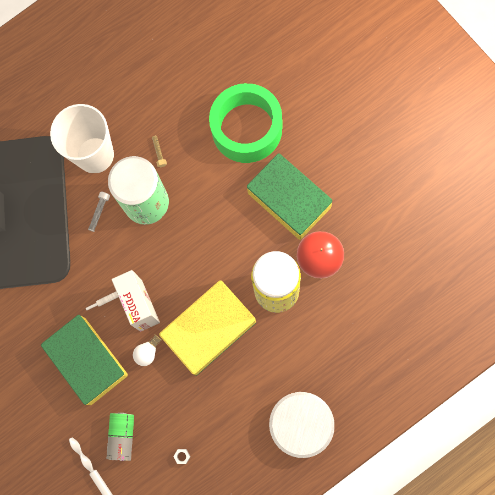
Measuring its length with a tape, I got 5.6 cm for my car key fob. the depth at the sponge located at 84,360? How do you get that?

Physical span: about 10.8 cm
Endpoints: (60, 329), (107, 392)
Span in pixels = sqrt((107 - 60)^2 + (392 - 329)^2) = 79 px
Focal length: about 880 px
Depth = focal length * physical span / span in pixels = 880 * 10.8 / 79 = 120.3 cm
